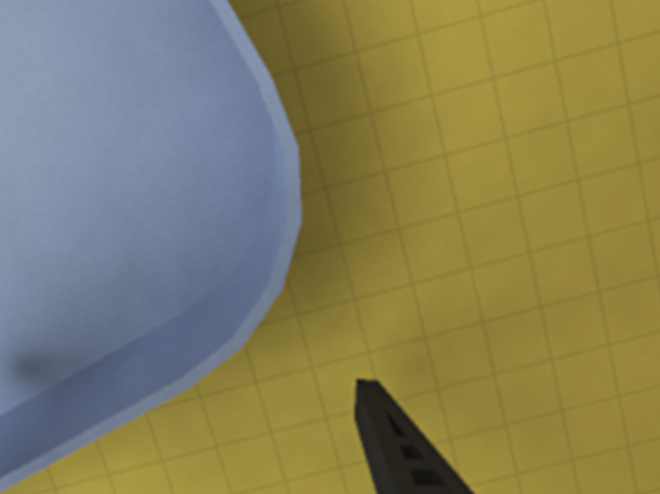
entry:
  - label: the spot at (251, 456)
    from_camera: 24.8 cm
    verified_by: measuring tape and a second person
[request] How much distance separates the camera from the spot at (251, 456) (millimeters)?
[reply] 248 mm.
